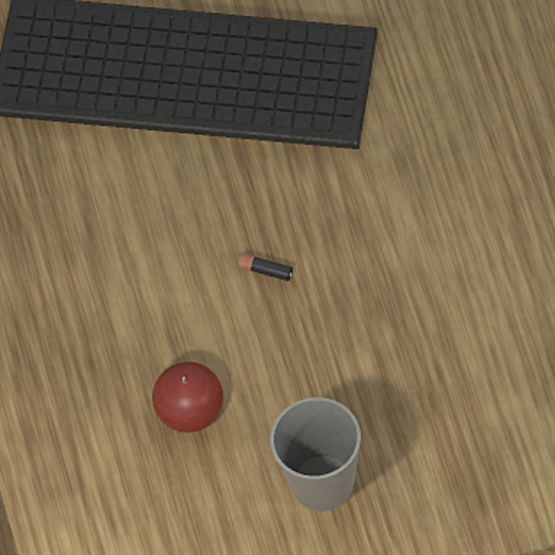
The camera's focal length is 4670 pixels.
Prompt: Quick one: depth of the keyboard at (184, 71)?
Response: about 4.49 metres

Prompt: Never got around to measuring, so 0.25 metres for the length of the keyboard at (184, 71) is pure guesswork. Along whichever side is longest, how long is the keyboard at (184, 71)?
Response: about 0.36 metres

